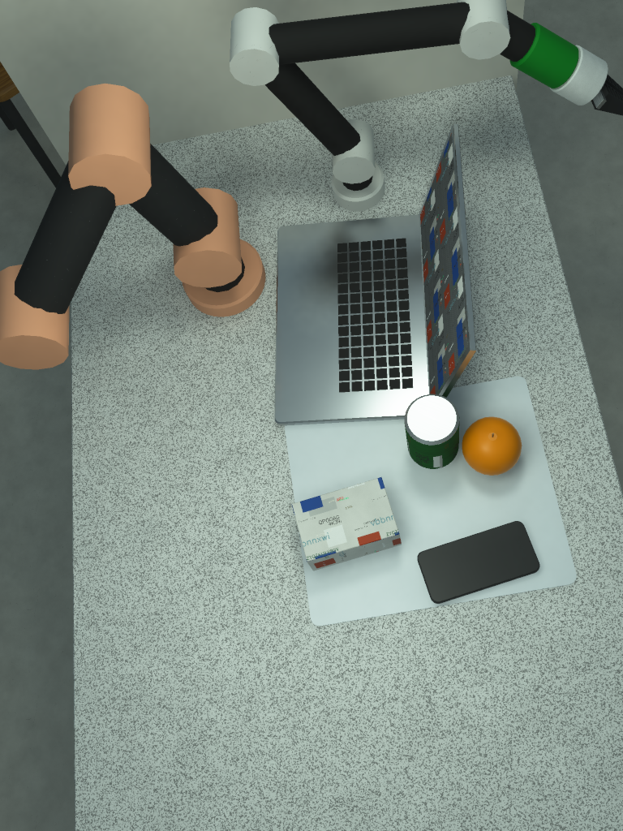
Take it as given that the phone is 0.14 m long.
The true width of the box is 0.118 m.
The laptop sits 1.246 m from the camera.
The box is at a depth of 1.09 m.
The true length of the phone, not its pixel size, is 0.14 m.
